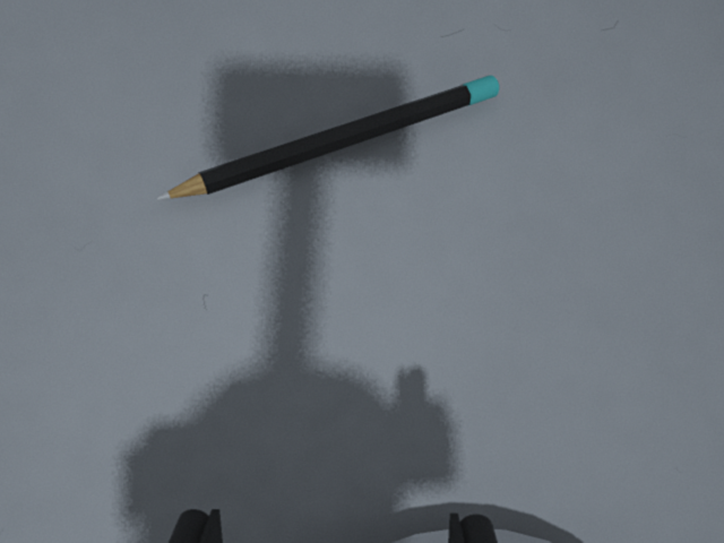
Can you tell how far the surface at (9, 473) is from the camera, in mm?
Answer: Approximately 176 millimeters.
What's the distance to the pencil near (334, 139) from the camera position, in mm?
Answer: Around 214 millimeters.
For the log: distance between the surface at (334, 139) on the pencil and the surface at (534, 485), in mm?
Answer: It's about 146 millimeters.
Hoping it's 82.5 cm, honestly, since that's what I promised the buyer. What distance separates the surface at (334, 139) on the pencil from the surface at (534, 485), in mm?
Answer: That's roughly 146 millimeters.
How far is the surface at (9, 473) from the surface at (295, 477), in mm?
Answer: 89 millimeters or so.
